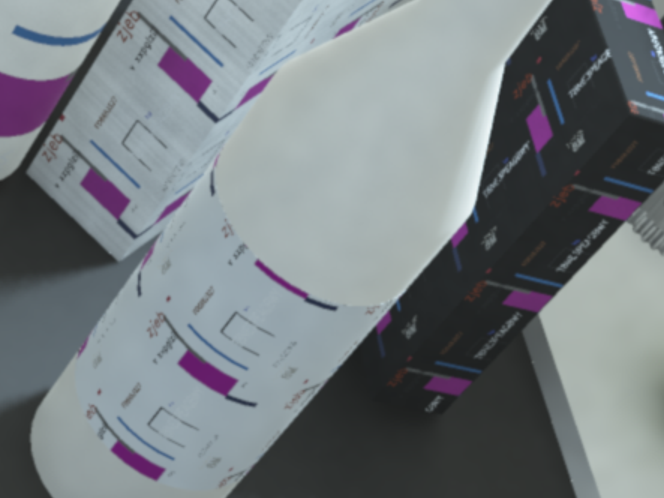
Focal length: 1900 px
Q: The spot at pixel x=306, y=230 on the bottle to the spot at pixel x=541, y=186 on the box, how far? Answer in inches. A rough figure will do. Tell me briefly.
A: Somewhere around 7 inches.
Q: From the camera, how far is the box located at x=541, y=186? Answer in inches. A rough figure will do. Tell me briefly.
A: Maybe 29 inches.
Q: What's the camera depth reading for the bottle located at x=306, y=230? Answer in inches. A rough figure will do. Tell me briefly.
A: Somewhere near 23 inches.
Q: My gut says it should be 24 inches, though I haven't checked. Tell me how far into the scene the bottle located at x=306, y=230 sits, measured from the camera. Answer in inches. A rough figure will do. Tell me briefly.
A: Close to 23 inches.
